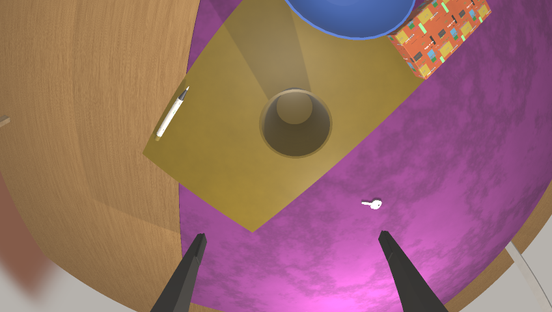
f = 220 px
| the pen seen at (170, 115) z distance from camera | 33.5 cm. |
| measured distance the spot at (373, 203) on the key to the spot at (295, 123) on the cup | 22.5 cm. |
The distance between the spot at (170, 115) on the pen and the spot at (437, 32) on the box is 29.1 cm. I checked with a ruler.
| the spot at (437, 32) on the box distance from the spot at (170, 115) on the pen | 29.1 cm. |
